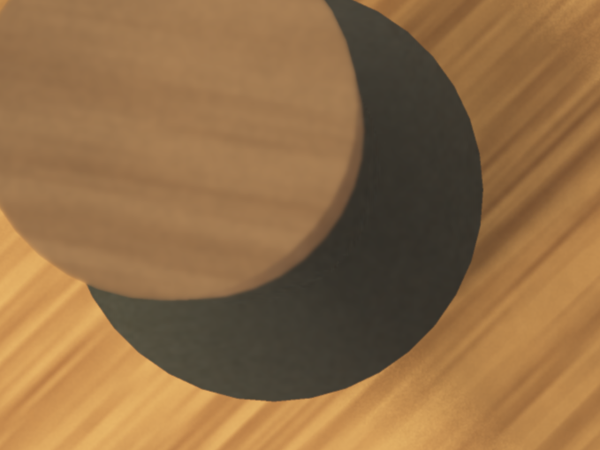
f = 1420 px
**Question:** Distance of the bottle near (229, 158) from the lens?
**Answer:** It's about 11.1 cm away.

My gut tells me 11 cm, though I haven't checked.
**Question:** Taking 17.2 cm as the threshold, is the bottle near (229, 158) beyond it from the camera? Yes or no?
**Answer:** No

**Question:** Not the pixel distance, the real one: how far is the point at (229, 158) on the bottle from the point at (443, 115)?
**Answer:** Straight line: 8.4 cm.

